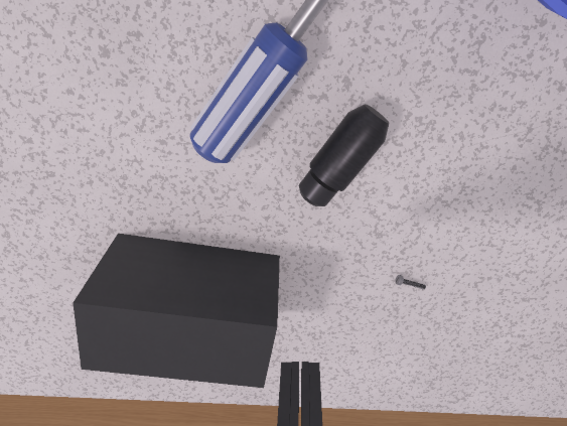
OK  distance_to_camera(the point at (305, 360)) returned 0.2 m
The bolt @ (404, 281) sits 0.17 m from the camera.
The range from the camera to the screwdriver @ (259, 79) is 0.12 m.
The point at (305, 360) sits 0.2 m from the camera.
